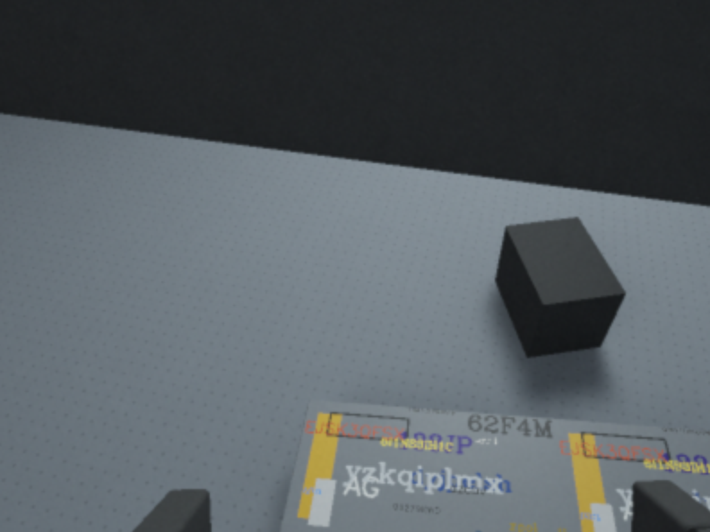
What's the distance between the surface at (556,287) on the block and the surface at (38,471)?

35.9 cm or so.

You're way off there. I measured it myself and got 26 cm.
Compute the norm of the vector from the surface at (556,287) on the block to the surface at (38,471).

26 cm

